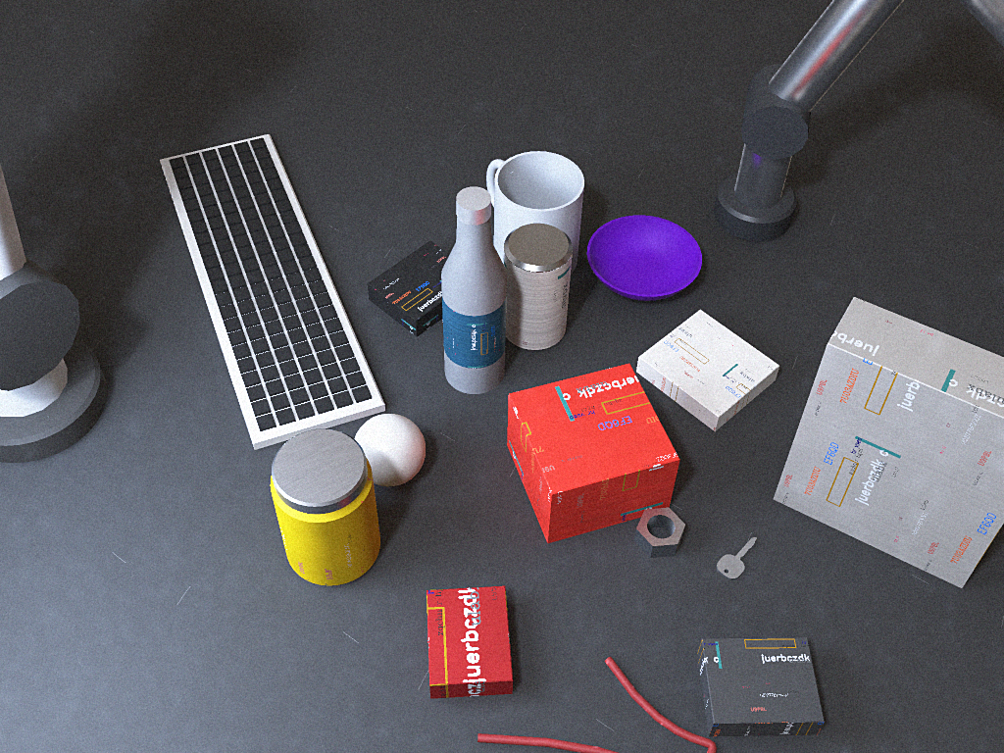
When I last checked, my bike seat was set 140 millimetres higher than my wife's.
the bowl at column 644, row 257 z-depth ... 1283 millimetres
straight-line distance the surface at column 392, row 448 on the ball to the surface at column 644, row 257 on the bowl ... 396 millimetres
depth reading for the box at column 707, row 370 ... 1157 millimetres
